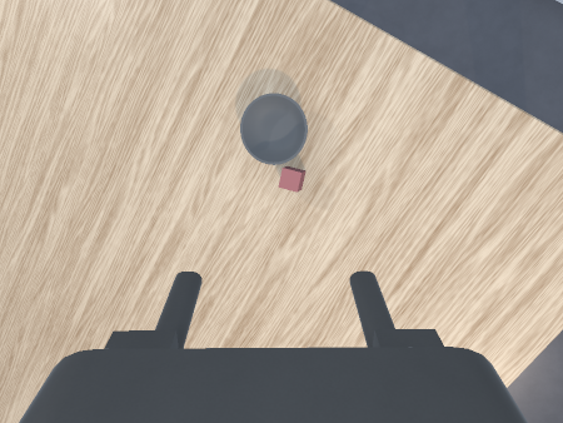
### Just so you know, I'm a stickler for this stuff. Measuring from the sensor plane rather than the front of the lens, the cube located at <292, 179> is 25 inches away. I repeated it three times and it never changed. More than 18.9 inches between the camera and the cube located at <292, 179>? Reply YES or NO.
YES.

